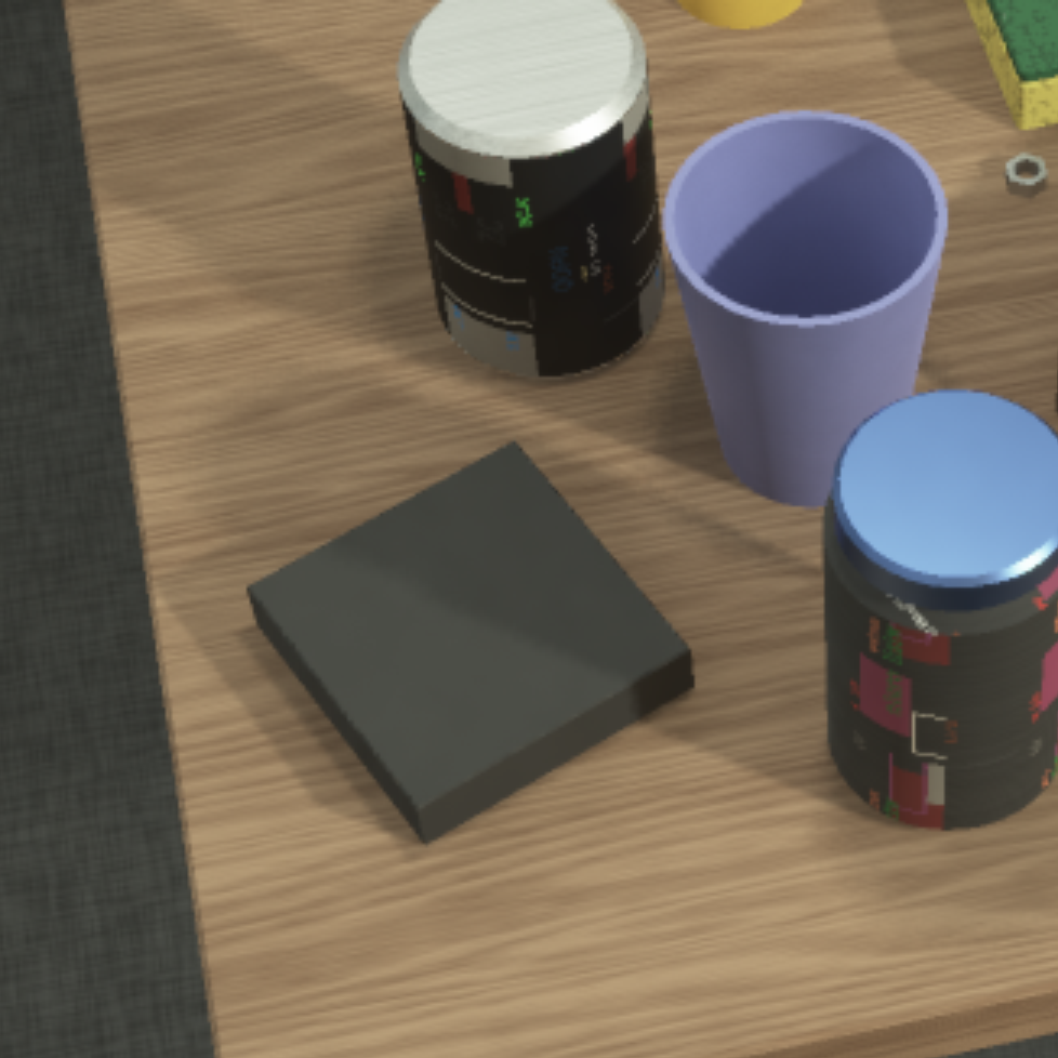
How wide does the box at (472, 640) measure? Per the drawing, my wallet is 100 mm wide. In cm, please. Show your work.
Distance from the camera ≈ 96.6 cm
Opposite edges: (329, 720), (609, 555)
Span in pixels = sqrt((609 - 329)^2 + (720 - 555)^2) = 325 px
Focal length ≈ 3260 px
Actual span = distance from the camera * span in pixels / focal length = 96.6 * 325 / 3260 = 9.6 cm
